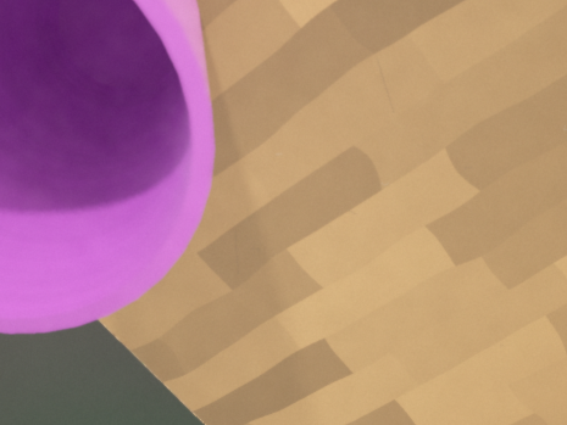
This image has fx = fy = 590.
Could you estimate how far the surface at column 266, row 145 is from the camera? 0.199 meters.
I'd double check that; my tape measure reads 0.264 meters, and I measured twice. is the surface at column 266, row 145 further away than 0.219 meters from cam yep
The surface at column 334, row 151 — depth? The camera is 0.267 meters from the surface at column 334, row 151.
